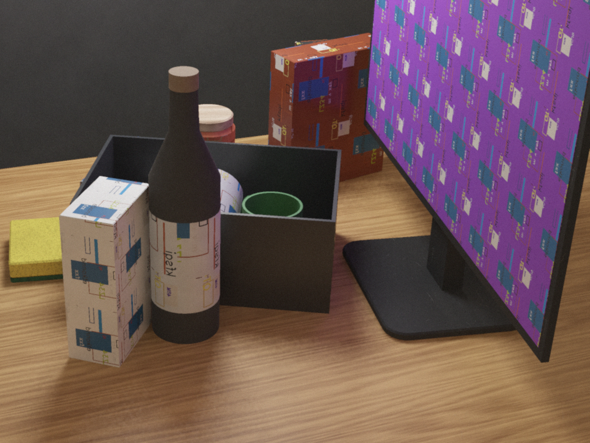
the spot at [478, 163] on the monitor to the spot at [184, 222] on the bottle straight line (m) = 0.31
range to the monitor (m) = 1.073
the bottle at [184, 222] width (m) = 0.074
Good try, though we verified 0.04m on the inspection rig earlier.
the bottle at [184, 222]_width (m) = 0.04
